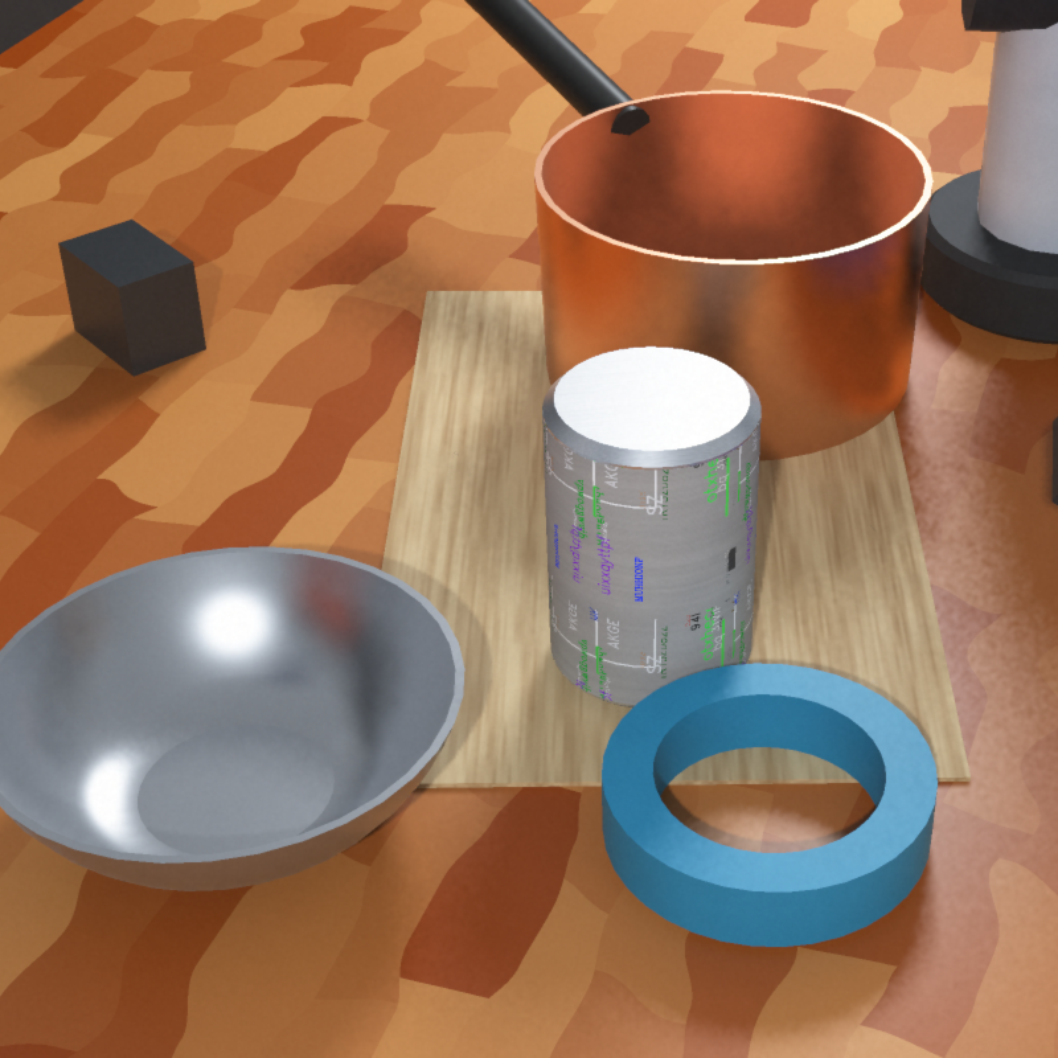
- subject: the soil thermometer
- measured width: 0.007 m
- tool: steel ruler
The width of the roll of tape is 0.106 m.
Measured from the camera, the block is 0.868 m away.
